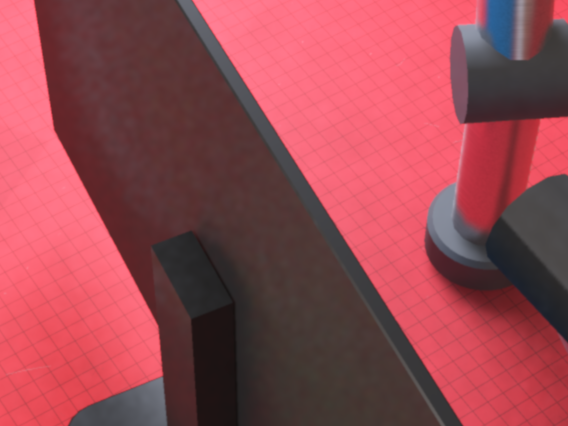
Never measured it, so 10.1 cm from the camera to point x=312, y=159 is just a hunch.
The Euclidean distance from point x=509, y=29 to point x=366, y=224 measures 26.2 cm.
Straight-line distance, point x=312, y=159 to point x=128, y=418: 28.1 cm.
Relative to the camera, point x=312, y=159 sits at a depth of 132.1 cm.
